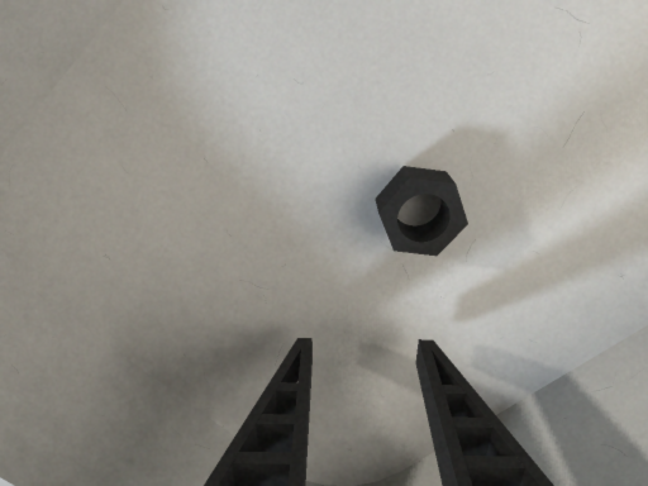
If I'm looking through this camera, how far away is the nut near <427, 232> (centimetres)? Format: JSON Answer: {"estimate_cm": 12.1}
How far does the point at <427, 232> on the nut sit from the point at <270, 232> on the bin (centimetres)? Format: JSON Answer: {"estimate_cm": 4.2}
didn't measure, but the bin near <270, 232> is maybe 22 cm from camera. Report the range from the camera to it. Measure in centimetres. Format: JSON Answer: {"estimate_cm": 12.7}
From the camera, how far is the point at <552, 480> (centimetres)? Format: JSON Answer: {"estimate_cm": 12.7}
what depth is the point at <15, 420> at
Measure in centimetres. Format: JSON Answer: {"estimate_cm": 10.9}
